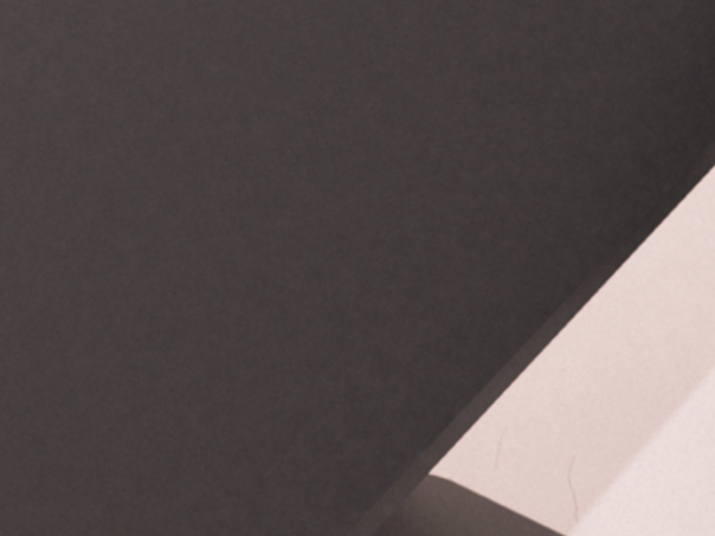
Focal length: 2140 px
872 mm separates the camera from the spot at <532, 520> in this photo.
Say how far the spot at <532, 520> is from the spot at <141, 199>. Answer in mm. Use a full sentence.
The direct distance between the spot at <532, 520> and the spot at <141, 199> works out to 347 mm.
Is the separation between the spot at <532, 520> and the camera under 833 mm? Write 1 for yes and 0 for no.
0
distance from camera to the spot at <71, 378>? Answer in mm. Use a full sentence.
The distance between the lens and the spot at <71, 378> is 576 mm.
